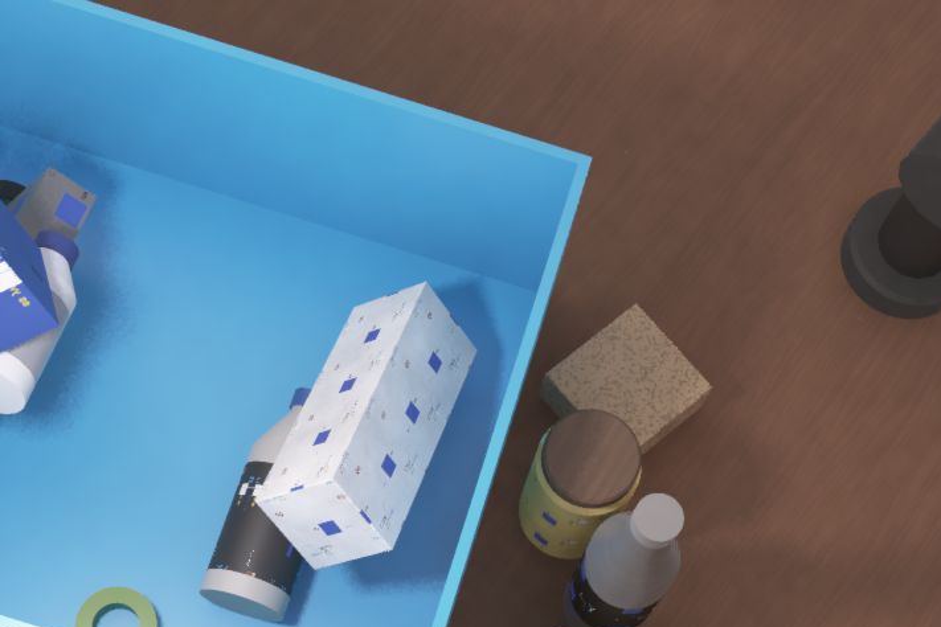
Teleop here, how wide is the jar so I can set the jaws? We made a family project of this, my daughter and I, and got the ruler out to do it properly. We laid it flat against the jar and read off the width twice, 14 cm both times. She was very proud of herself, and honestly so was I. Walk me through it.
Real size ≈ 14.0 cm, as given
Answer: 14.0 cm
